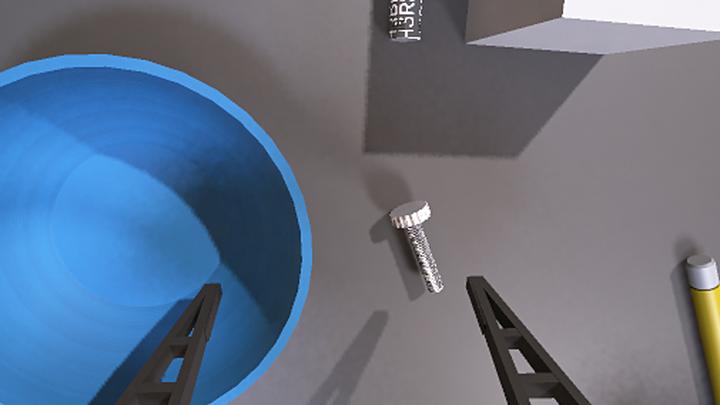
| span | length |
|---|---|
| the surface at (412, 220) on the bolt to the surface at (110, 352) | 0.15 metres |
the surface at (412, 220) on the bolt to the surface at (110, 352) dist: 0.15 metres
